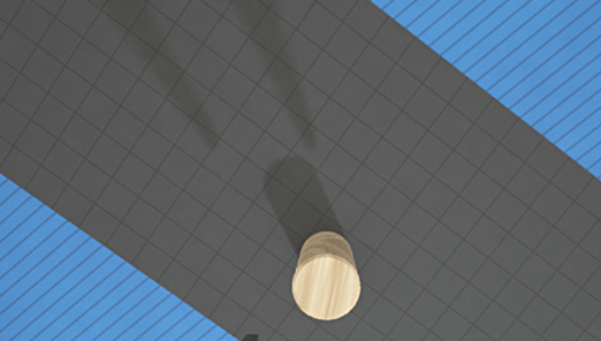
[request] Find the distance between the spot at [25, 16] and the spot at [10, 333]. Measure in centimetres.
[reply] 20.4 centimetres
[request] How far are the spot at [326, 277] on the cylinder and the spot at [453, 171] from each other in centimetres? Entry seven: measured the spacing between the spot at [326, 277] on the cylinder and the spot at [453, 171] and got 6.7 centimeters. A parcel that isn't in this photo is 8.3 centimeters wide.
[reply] 6.7 centimetres
